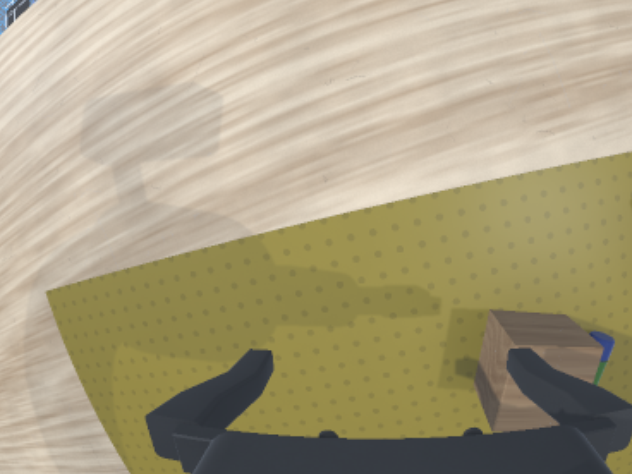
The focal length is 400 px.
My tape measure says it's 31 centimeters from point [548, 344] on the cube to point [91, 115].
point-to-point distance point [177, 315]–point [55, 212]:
12.5 centimeters
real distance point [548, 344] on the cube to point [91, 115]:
31 centimeters
